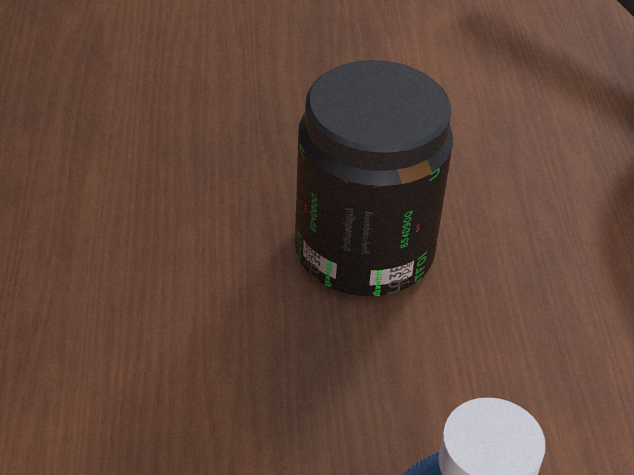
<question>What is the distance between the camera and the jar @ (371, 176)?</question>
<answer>51.8 centimeters</answer>
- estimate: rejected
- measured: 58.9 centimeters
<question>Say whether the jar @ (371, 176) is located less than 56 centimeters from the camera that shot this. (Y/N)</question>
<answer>N</answer>
